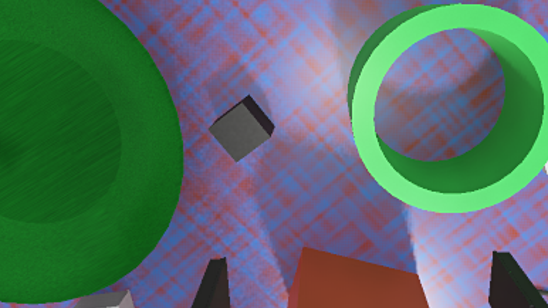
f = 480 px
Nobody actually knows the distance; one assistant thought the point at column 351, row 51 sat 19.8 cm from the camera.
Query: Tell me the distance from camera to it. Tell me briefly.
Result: Approximately 24.8 cm.
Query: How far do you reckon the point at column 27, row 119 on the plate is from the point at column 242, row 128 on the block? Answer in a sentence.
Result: That's roughly 12.1 cm.
